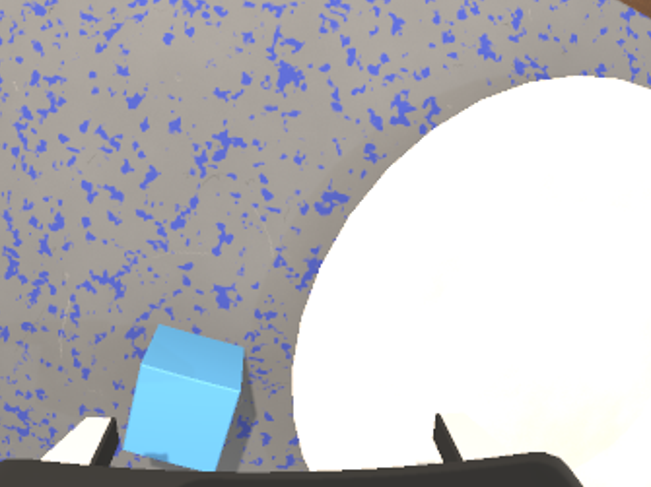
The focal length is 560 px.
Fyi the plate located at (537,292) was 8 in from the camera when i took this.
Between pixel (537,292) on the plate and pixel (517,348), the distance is 1 in.
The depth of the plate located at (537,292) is 8 in.
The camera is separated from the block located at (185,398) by 7 in.
